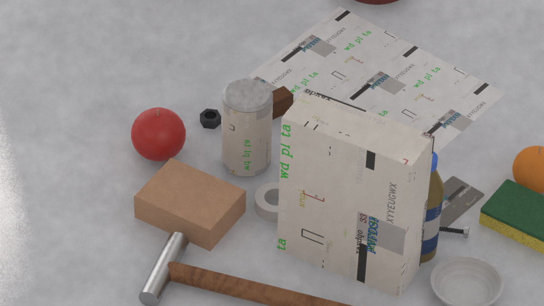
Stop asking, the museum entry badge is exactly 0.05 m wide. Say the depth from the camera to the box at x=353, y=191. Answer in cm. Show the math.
Real size ~ 19.0 cm
Edge pixels: (279, 166), (425, 220)
Size in pixels = sqrt((425 - 279)**2 + (220 - 166)**2) = 156 px
Focal length ~ 1870 px
Depth = focal length * real size / size in pixels = 1870 * 19.0 / 156 = 227.8 cm
